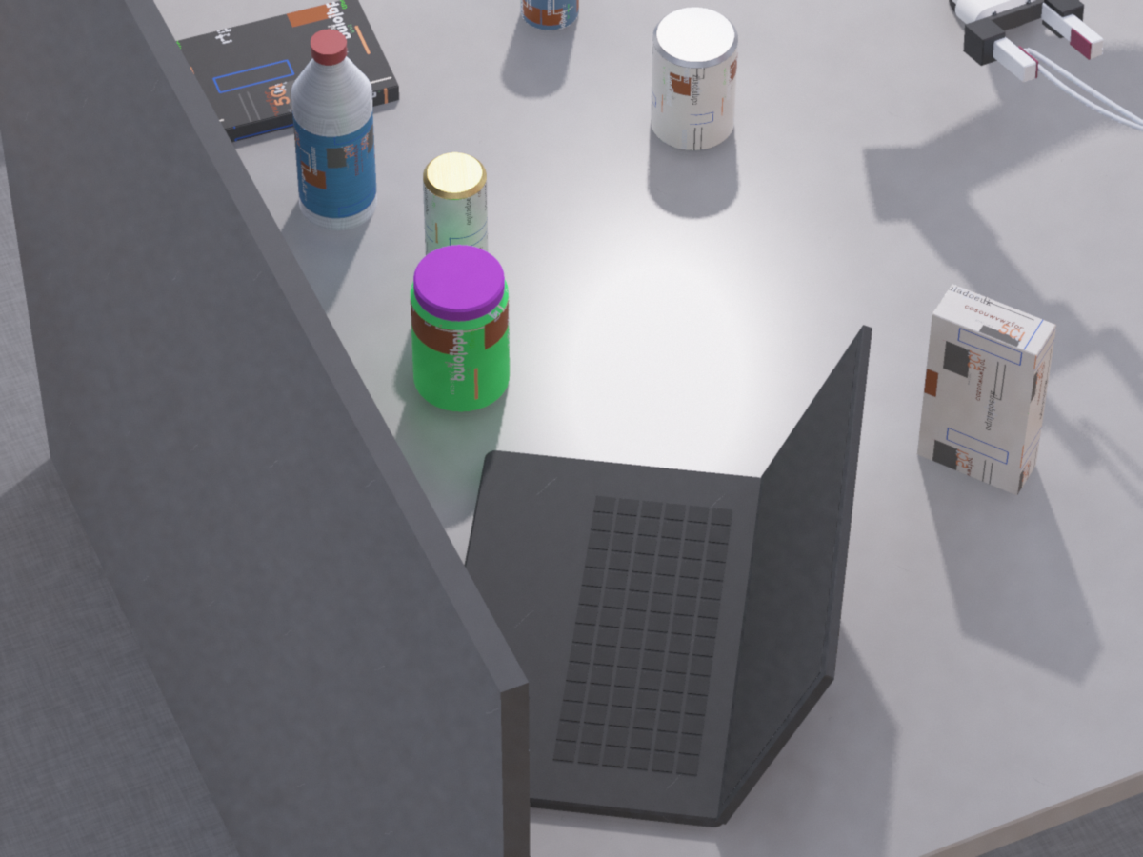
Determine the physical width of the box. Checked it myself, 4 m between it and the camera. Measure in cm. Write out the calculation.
Distance from the camera ≈ 400.0 cm (from the question)
Opposite edges: (925, 381), (1045, 398)
Size in pixels = √((1045 − 925)² + (398 − 381)²) = 121 px
Focal length ≈ 3950 px
Actual size = distance from the camera × size in pixels / focal length = 400.0 × 121 / 3950 = 12.3 cm
